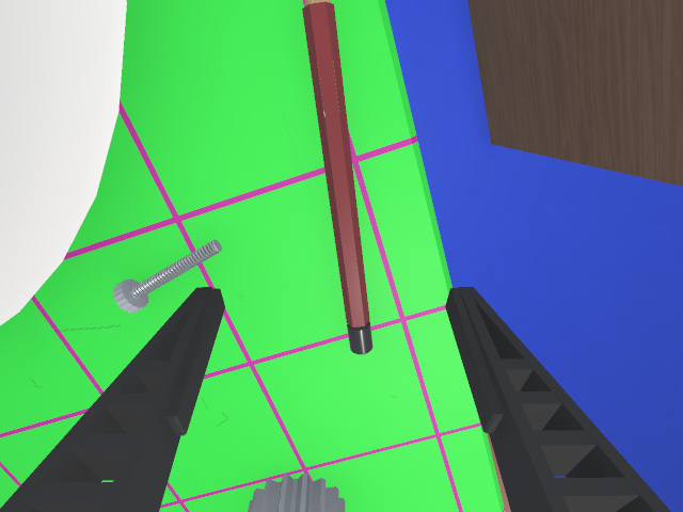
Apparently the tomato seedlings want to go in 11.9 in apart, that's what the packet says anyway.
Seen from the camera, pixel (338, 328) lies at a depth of 4.7 in.
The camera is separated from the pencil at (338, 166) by 3.7 in.
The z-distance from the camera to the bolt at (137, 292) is 4.2 in.
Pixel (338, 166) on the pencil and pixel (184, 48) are 1.8 in apart.
